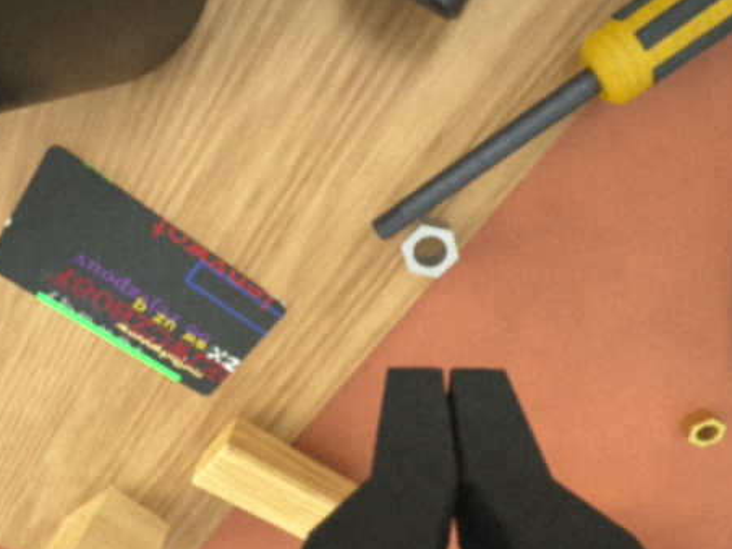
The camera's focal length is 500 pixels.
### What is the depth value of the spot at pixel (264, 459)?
approximately 190mm

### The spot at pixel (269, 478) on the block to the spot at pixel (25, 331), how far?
approximately 103mm

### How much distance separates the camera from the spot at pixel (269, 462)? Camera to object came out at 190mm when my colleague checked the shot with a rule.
190mm

